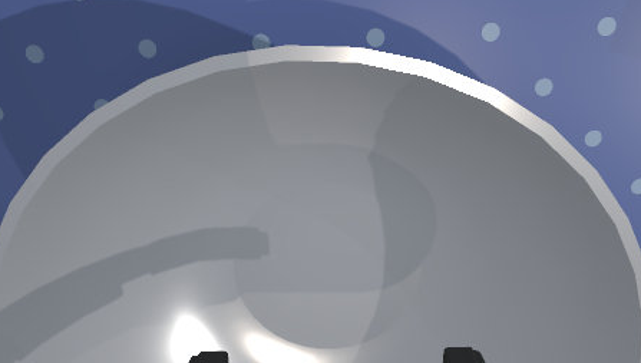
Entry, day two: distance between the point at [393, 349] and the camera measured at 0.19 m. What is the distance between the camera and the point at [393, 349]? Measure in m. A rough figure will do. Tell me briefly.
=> The camera is 0.19 m from the point at [393, 349].
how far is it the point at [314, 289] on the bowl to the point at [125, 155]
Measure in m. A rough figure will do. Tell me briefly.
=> I get 0.08 m.
